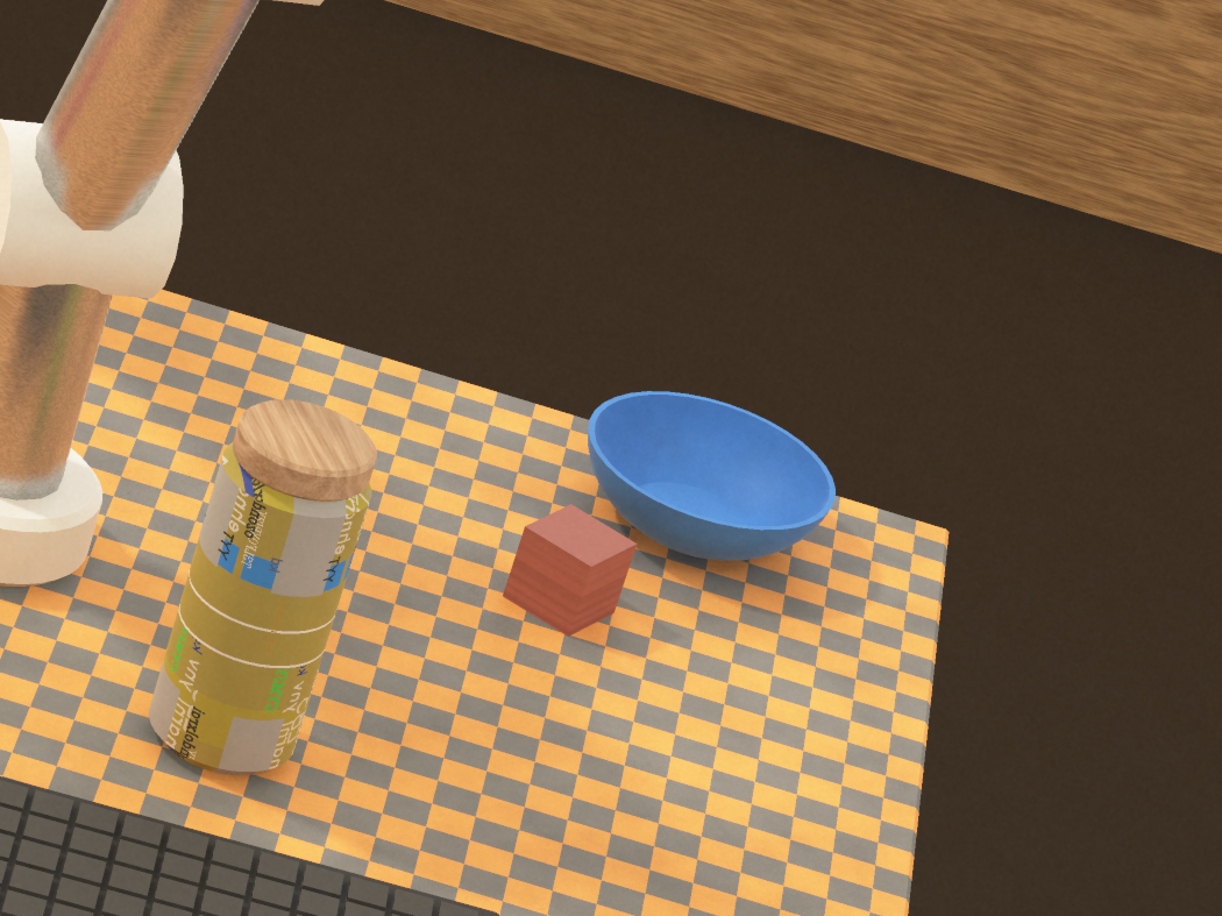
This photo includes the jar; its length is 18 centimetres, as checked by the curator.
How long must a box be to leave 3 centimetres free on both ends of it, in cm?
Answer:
24 centimetres
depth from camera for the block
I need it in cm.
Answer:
~282 centimetres
